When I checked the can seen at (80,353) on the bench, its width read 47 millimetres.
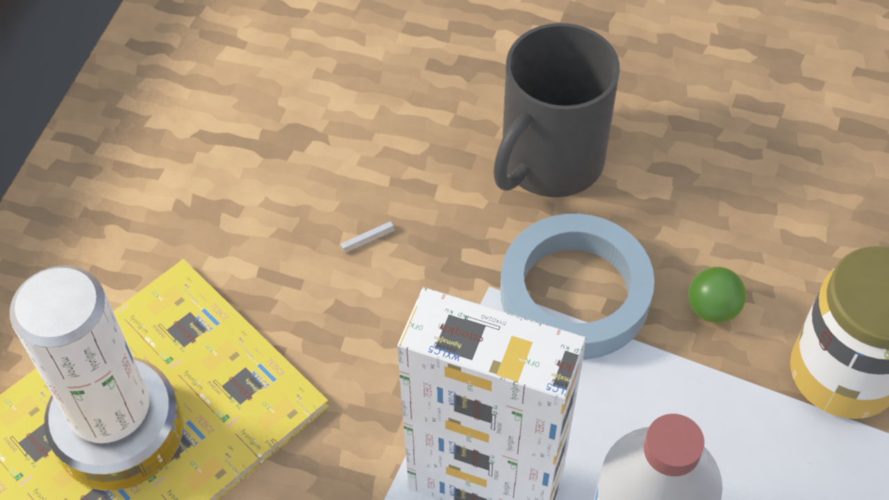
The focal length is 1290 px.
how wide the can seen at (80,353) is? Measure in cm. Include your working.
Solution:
True span: about 4.7 cm (from the question)
There's nothing to calculate: the width is 4.7 cm.
